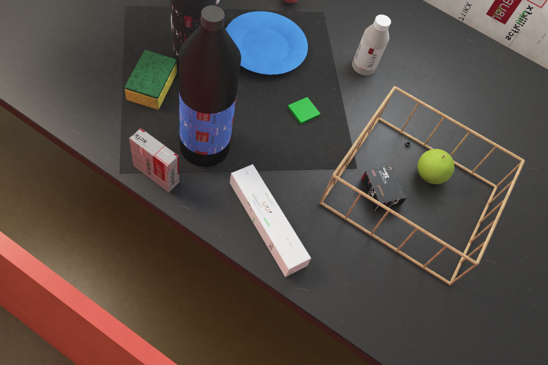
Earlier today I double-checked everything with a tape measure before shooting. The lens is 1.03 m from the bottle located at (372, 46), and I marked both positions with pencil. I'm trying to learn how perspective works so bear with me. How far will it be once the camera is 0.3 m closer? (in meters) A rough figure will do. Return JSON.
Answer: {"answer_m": 0.73}
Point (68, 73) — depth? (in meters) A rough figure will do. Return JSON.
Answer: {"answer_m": 0.99}
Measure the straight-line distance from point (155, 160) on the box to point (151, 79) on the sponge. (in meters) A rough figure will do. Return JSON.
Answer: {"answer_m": 0.2}
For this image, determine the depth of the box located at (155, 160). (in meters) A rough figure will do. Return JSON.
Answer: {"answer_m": 0.84}
